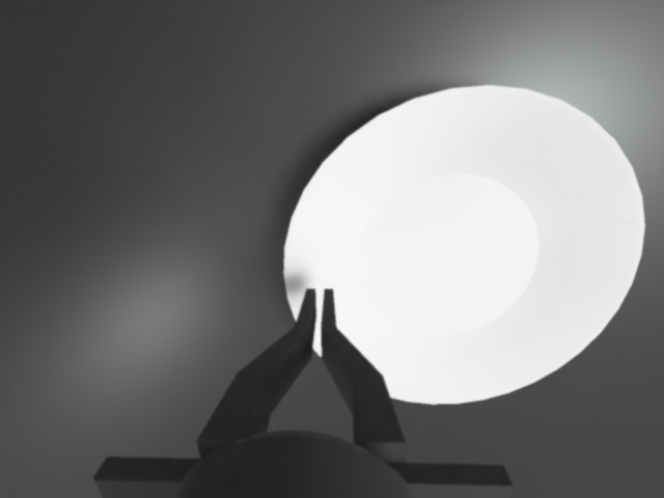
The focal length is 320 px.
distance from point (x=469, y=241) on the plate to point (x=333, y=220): 79 millimetres
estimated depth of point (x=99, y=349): 229 millimetres
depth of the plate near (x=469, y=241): 181 millimetres
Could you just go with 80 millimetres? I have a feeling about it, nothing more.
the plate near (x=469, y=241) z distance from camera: 181 millimetres
